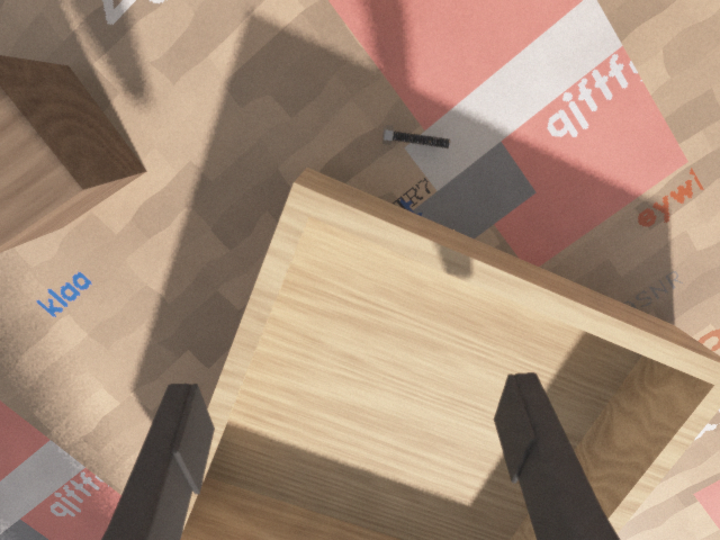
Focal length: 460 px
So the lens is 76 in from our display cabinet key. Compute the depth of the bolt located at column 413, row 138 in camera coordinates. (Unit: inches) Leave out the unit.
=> 5.1
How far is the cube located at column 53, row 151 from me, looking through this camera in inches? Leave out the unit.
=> 4
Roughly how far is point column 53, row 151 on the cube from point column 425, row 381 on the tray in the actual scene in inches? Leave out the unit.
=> 4.9
